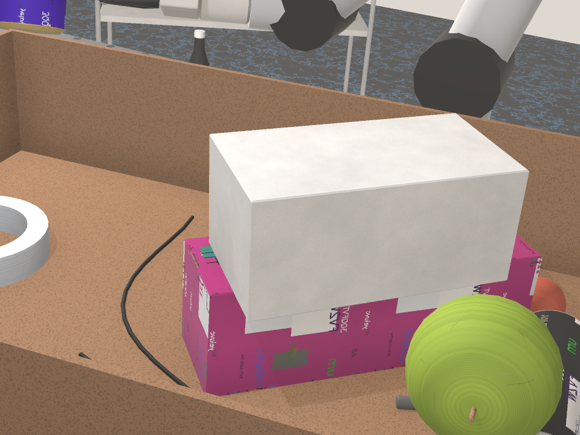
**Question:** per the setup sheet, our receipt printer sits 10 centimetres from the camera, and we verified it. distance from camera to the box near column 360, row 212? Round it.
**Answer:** I'd estimate 47 centimetres.

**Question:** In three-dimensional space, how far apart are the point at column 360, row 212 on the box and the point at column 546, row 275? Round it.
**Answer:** The distance is about 29 centimetres.

